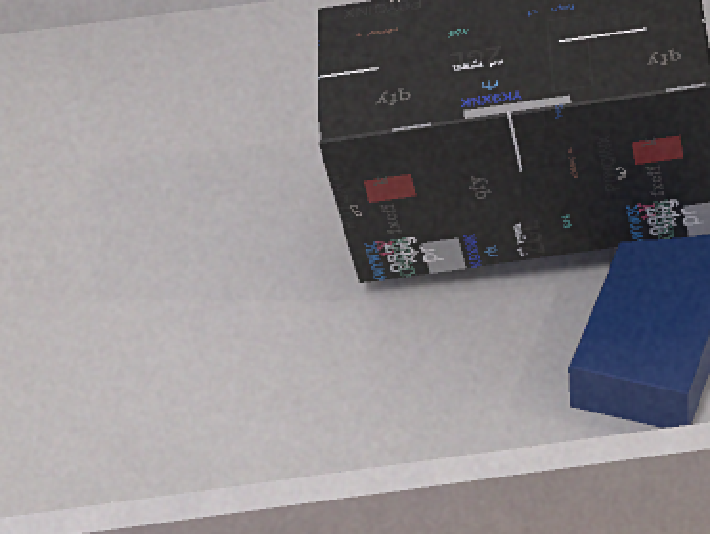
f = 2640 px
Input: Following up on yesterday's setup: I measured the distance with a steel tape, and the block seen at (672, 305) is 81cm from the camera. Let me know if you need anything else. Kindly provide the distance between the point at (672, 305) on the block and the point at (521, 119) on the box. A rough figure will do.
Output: 8cm.
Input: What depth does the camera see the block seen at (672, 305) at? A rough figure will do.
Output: 81cm.
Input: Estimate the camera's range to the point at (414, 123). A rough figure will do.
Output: 79cm.
